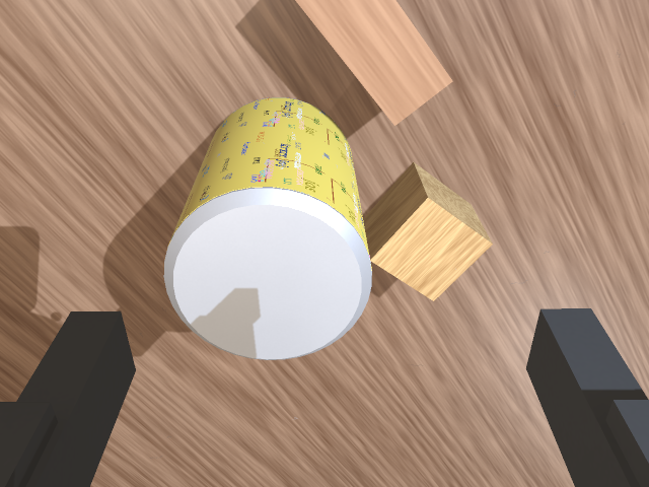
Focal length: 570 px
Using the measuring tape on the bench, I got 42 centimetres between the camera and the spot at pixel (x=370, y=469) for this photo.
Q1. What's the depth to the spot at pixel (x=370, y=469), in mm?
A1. 420 millimeters

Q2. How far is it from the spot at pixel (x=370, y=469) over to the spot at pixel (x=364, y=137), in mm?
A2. 258 millimeters

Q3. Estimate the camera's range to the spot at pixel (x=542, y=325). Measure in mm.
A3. 83 millimeters

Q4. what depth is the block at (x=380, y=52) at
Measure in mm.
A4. 227 millimeters

